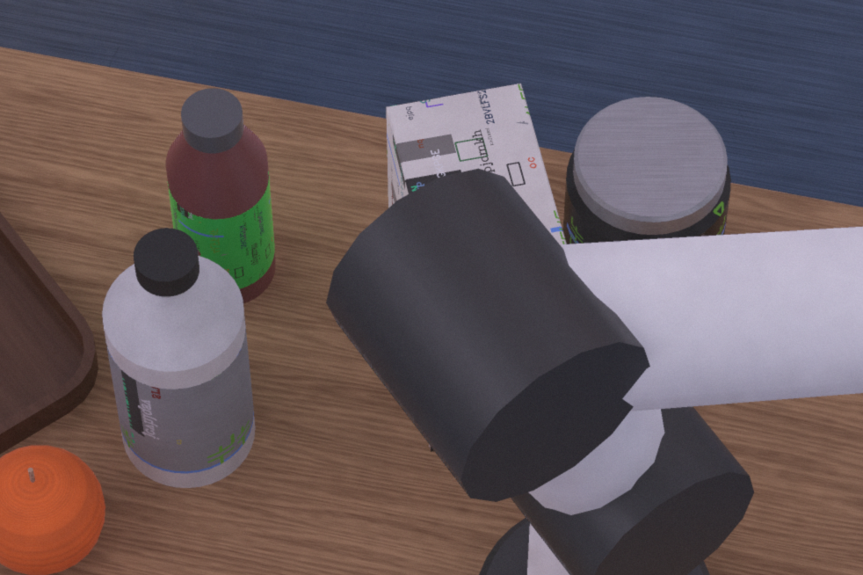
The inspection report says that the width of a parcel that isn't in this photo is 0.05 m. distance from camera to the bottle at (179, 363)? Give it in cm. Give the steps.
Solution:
Real span ≈ 6.6 cm
Endpoints: (110, 365), (247, 350)
Apparent span = √((247 - 110)² + (365 - 350)²) = 138 px
Focal length ≈ 3160 px
Depth = focal length × real span / apparent span = 3160 × 6.6 / 138 = 151.1 cm
